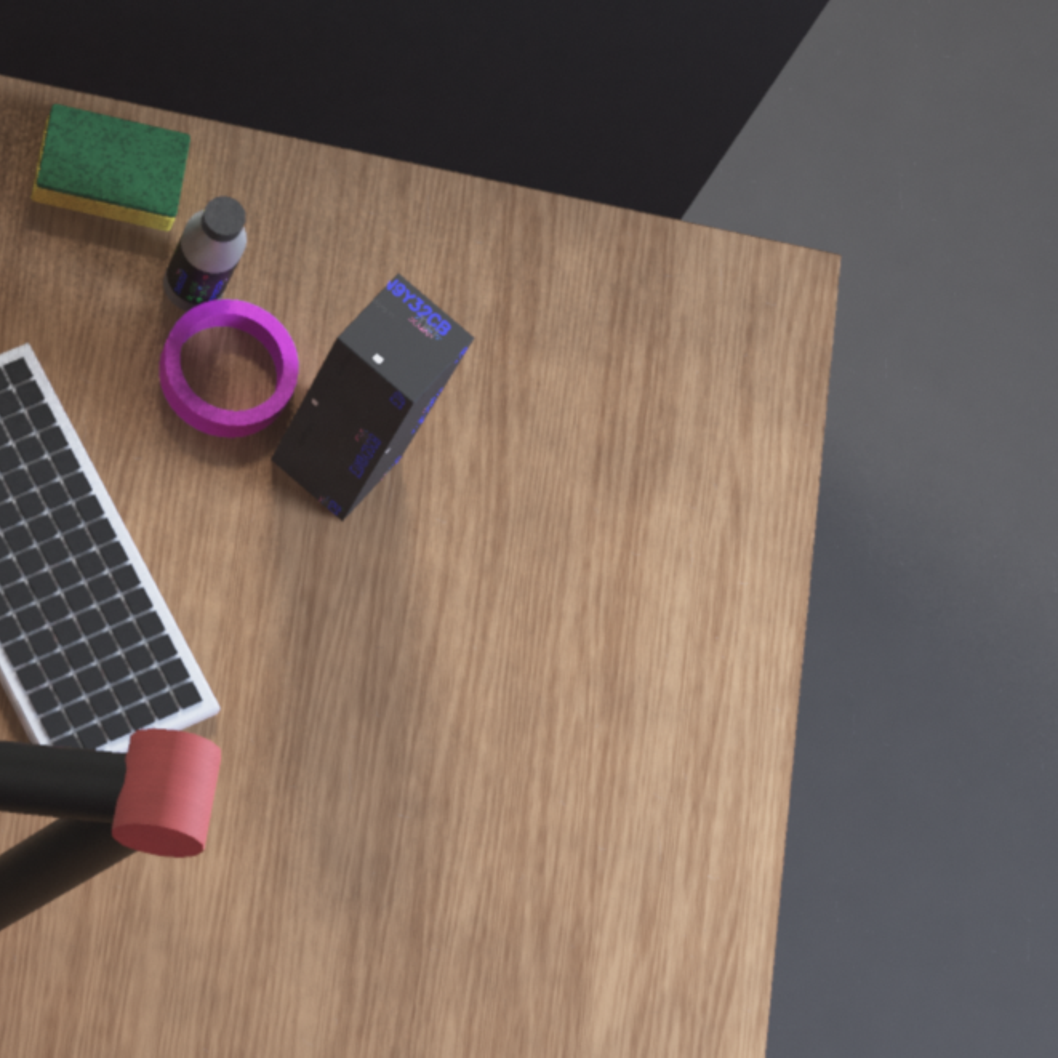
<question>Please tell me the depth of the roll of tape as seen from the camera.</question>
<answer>332 centimeters</answer>
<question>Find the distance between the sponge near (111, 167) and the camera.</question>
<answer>333 centimeters</answer>
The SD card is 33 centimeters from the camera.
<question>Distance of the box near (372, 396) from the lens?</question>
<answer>311 centimeters</answer>
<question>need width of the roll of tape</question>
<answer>10 centimeters</answer>
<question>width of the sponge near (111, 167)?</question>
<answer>7 centimeters</answer>
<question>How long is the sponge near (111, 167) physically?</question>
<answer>10 centimeters</answer>
